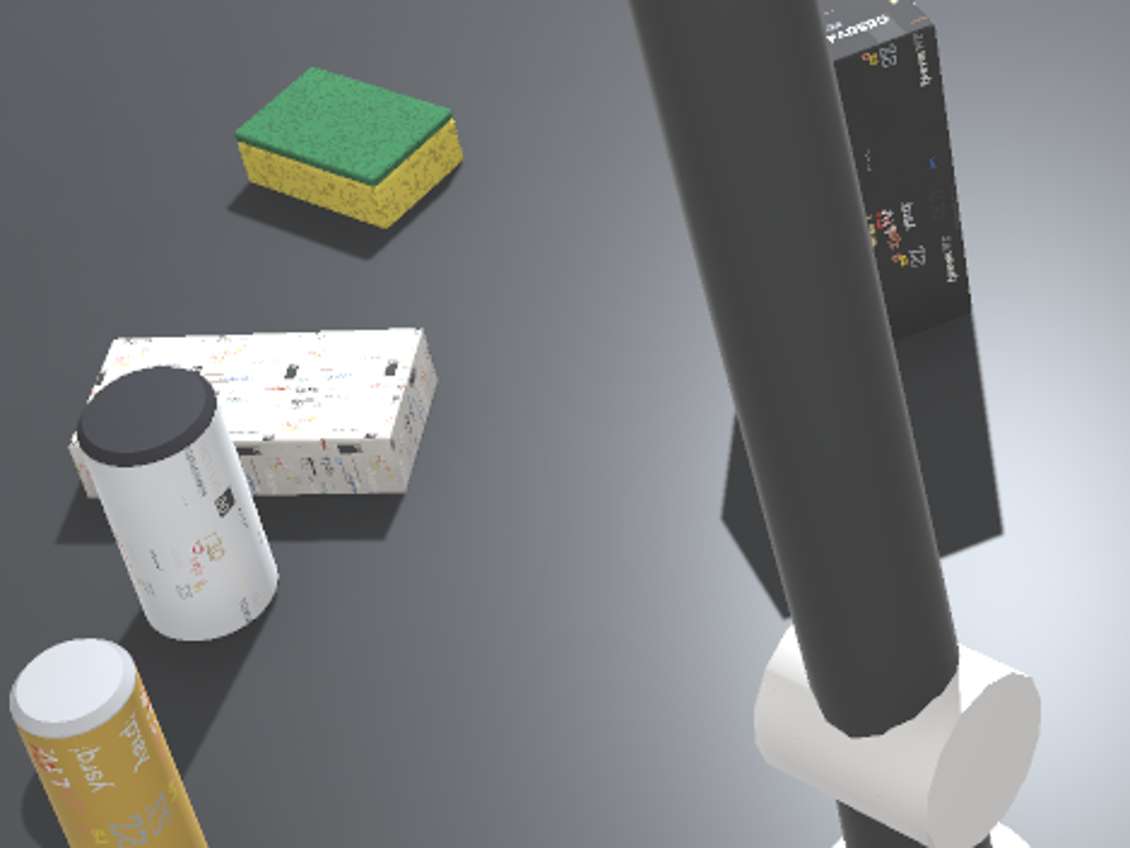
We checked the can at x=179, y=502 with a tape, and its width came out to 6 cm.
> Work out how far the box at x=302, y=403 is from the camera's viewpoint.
131 cm
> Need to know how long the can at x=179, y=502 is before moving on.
12 cm
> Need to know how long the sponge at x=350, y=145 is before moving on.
11 cm
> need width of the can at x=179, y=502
6 cm
